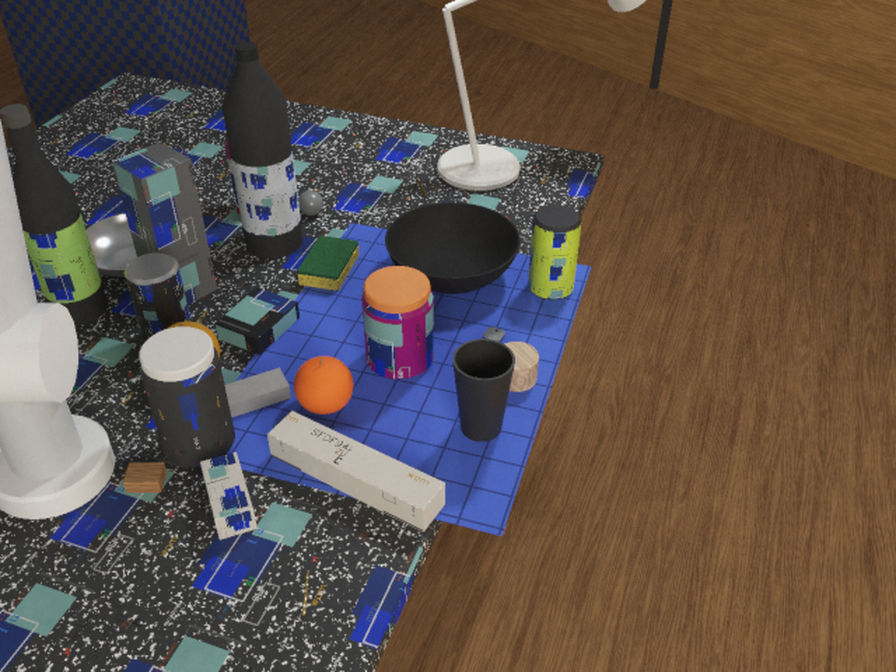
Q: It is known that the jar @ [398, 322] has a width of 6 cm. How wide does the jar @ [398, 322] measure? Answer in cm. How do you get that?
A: True size: about 6.0 cm, as given
No estimate is needed, so the answer is 6.0 cm.
